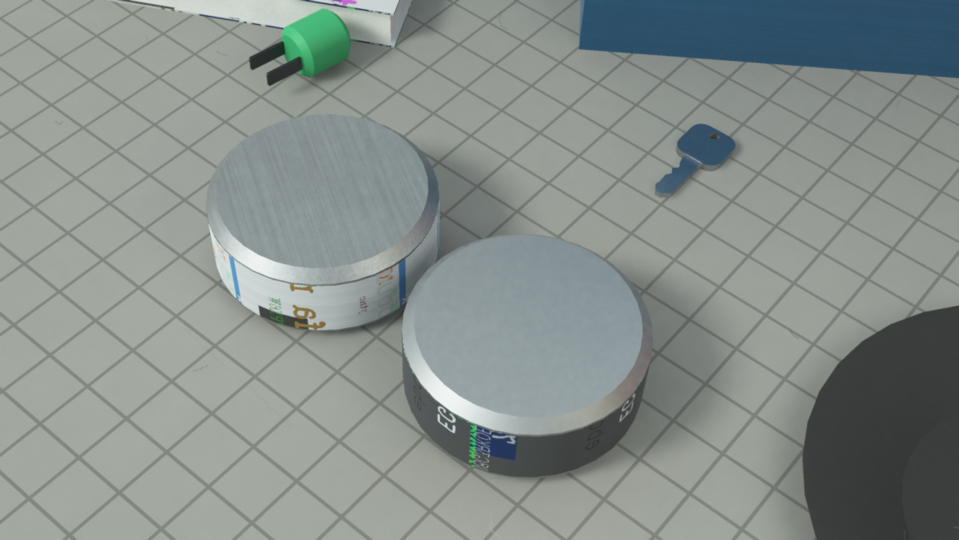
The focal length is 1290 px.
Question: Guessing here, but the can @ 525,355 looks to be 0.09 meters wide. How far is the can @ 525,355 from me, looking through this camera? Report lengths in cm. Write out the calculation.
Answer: Physical span ≈ 8.2 cm
Edges: (402, 351), (650, 361)
Span in the image = √((650 - 402)² + (361 - 351)²) = 248 px
Depth = focal length · physical span / span in the image = 1290 · 8.2 / 248 = 42.7 cm
